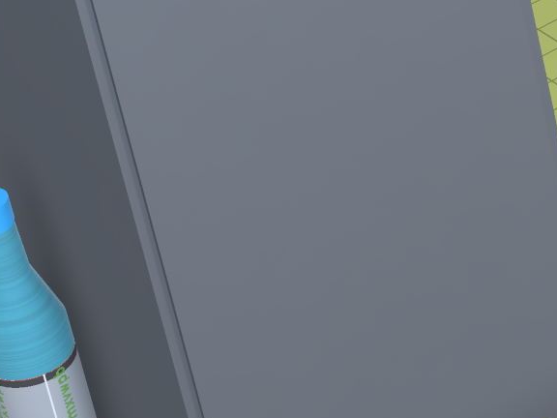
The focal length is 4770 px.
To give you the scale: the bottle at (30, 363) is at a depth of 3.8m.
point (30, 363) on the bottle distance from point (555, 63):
0.73m.
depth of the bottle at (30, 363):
3.8m.
